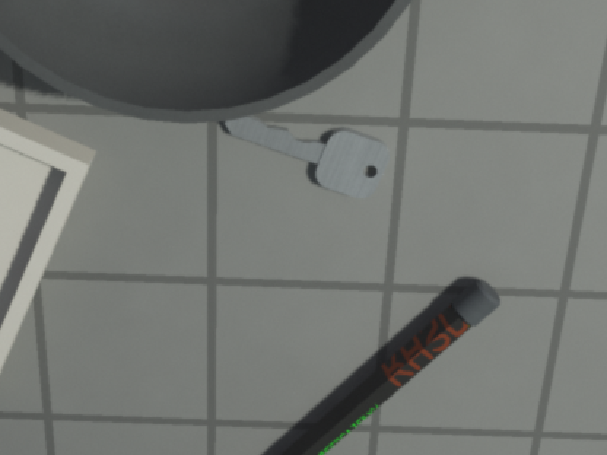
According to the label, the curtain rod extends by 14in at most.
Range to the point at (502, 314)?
10.9in

